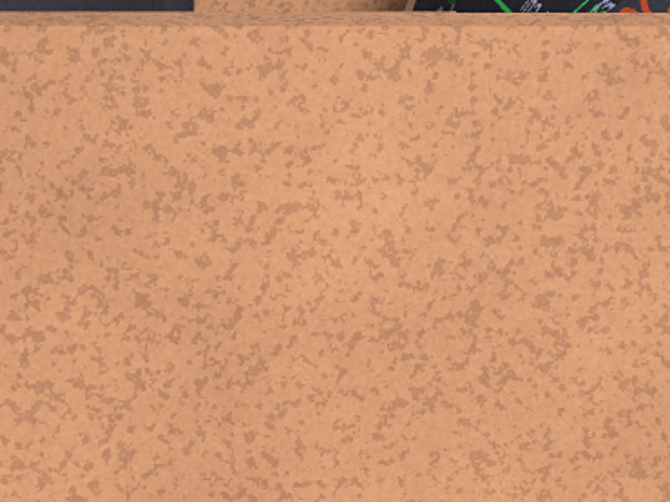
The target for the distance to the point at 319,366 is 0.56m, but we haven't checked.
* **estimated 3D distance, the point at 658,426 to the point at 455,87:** 0.05m
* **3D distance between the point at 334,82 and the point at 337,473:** 0.04m
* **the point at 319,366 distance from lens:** 0.41m
